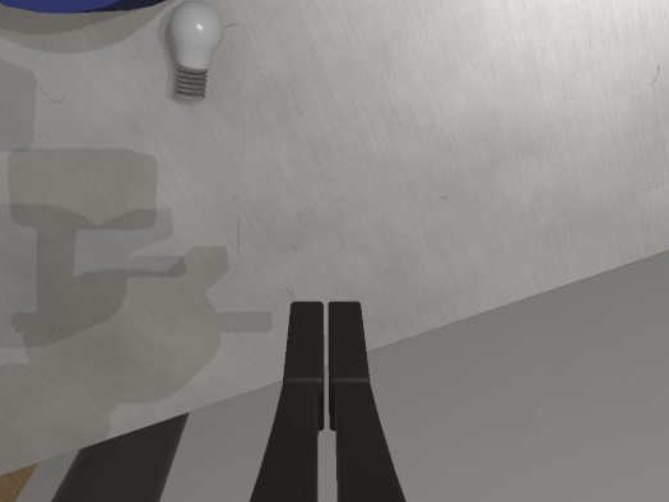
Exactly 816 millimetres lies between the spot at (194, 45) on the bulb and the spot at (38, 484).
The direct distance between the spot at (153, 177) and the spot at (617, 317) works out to 551 millimetres.
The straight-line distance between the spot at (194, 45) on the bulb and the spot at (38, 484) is 816 millimetres.
